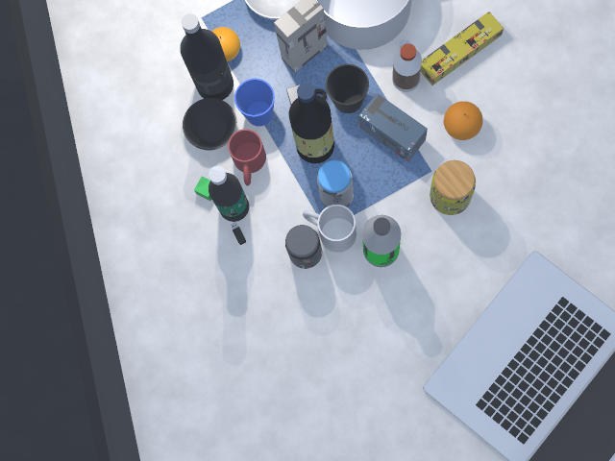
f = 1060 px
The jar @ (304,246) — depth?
Maybe 193 centimeters.
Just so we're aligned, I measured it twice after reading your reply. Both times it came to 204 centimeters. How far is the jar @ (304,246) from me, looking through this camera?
Based on your figure, 204 centimeters.
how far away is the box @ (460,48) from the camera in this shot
It's 220 centimeters away.
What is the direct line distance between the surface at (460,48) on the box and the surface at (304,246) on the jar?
It comes to 55 centimeters.
